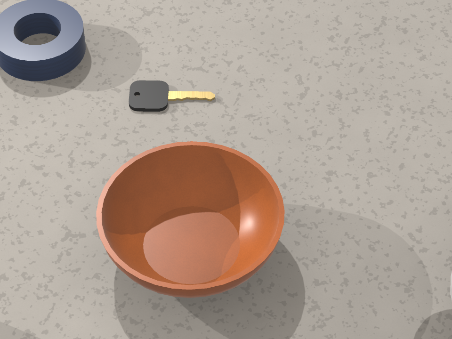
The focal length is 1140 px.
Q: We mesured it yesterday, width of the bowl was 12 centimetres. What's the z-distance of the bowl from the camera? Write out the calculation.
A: Actual span = 12.0 cm (given)
Opposite edges: (96, 213), (283, 225)
Span in the image = sqrt((283 - 96)**2 + (225 - 213)**2) = 187 px
Distance = focal length * actual span / span in the image = 1140 * 12.0 / 187 = 73.2 cm
